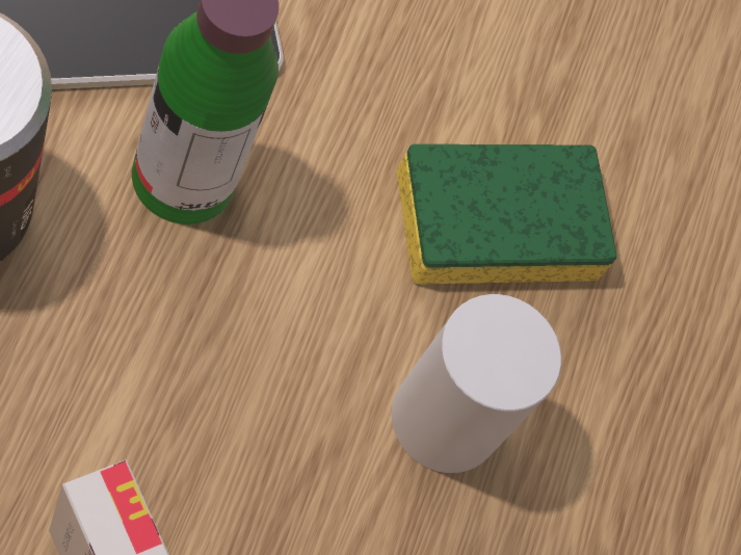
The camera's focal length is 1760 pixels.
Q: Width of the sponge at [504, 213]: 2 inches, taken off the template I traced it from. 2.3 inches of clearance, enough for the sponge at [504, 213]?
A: Yes.
